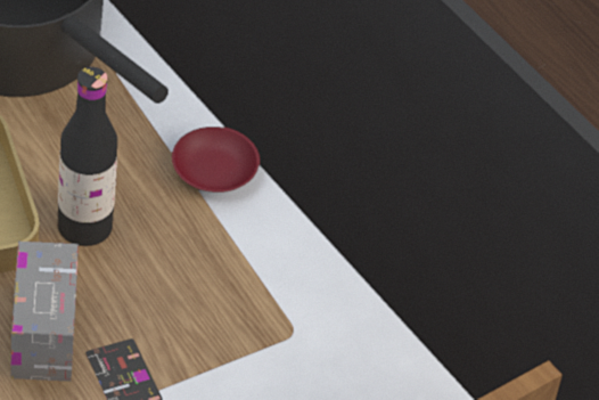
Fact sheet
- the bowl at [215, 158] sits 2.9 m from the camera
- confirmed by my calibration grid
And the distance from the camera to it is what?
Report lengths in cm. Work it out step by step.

Distance = 290.0 cm, as given
No estimate is needed, so the answer is 290.0 cm.
